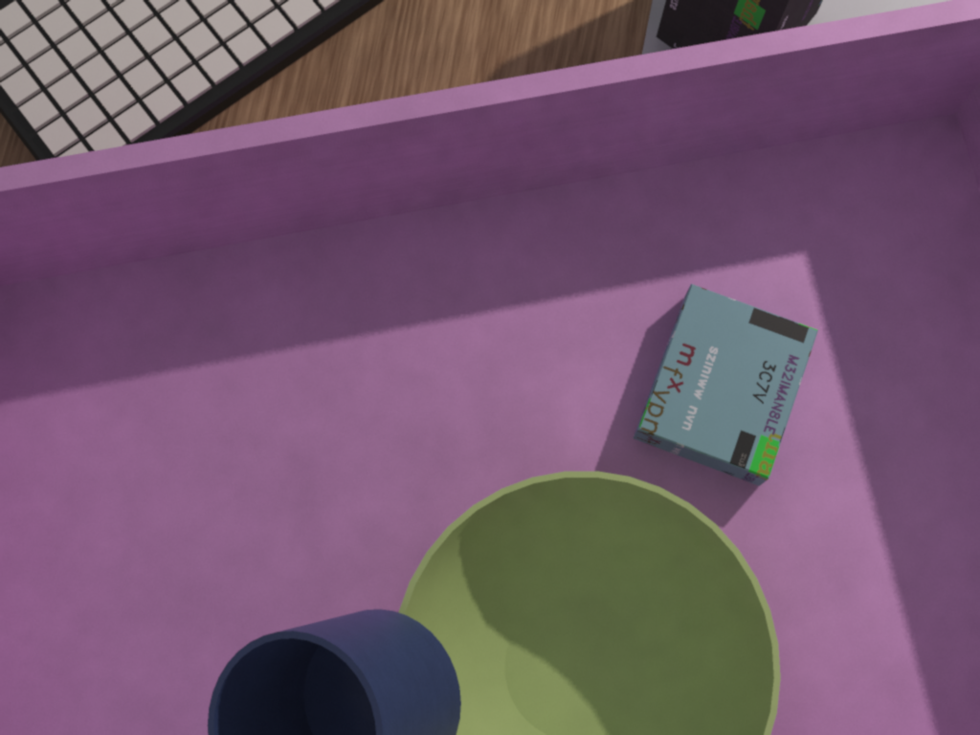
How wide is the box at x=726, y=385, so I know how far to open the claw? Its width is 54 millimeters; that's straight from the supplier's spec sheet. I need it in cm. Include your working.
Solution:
True size ~ 5.4 cm, as given
Answer: 5.4 cm
